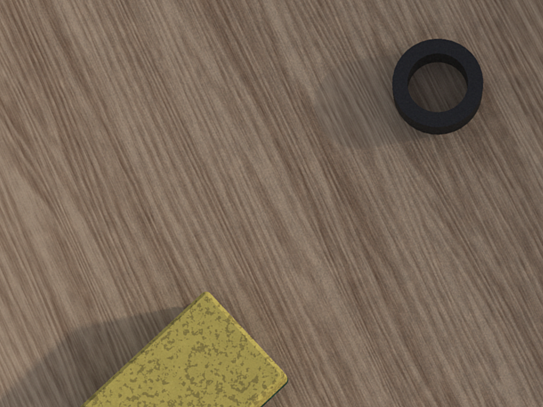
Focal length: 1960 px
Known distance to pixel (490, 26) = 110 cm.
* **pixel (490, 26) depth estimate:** 110 cm
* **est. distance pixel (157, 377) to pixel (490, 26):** 27.2 cm
